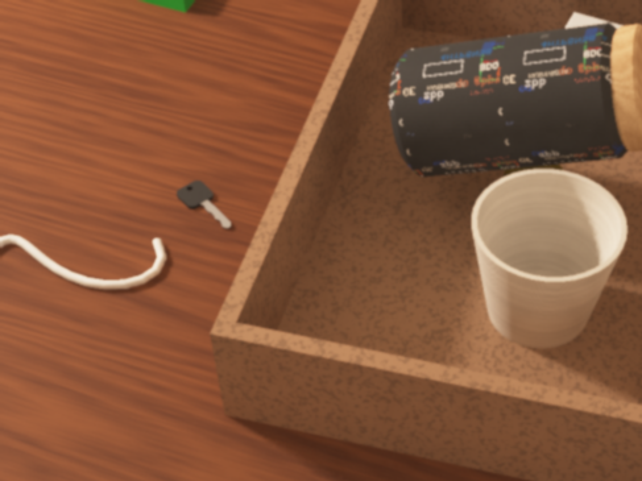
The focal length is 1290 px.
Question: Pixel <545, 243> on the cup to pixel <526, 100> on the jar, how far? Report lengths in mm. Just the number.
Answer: 92

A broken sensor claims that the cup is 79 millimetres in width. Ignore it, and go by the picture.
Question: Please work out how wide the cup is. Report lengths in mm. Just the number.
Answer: 83

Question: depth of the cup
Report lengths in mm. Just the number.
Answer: 797

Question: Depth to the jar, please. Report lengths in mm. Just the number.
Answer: 755

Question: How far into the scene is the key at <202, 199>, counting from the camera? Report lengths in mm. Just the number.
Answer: 853

